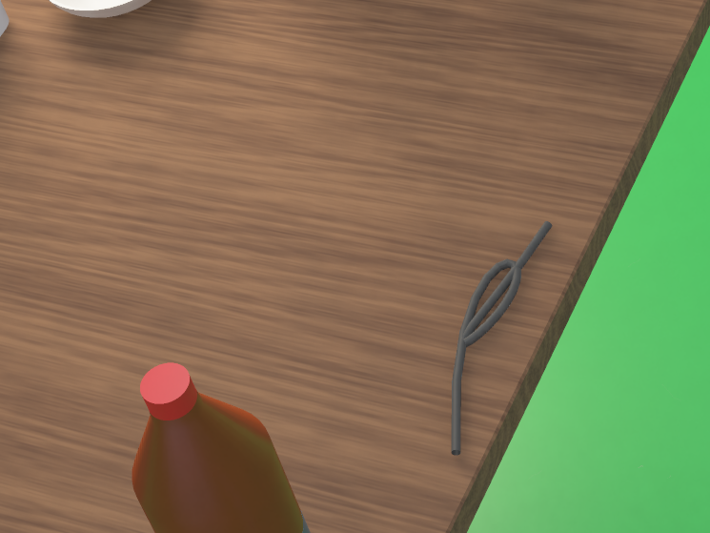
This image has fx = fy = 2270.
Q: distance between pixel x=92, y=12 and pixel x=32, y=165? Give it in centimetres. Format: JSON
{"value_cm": 16}

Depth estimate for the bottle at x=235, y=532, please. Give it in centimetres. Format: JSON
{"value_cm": 135}

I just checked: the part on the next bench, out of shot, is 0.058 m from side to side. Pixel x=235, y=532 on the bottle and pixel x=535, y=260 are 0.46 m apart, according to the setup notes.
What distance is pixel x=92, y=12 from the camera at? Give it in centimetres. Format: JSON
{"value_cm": 200}

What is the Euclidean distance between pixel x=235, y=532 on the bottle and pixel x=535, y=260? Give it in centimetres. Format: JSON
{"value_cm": 46}

